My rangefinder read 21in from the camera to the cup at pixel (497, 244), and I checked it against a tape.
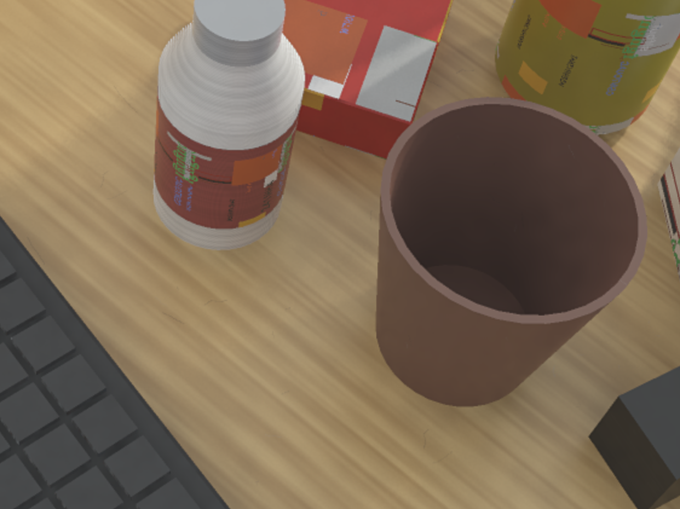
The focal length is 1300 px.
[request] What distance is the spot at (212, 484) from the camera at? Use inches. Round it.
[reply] Approx. 19in.
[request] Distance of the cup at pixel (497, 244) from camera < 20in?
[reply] No.
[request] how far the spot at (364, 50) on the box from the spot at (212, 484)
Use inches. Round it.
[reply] Approx. 8in.
